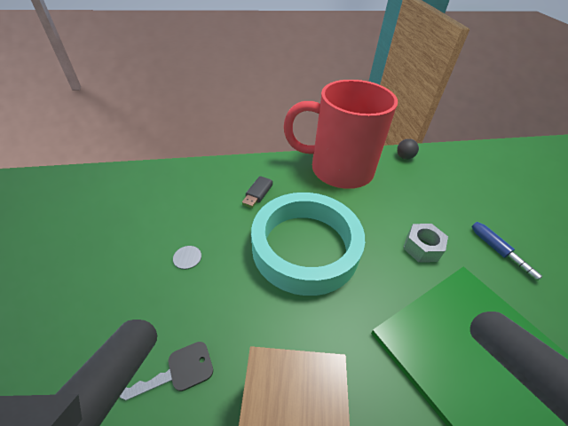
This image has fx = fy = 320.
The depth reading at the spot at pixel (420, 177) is 15 in.
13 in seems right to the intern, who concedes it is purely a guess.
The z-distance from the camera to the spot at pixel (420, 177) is 15 in.
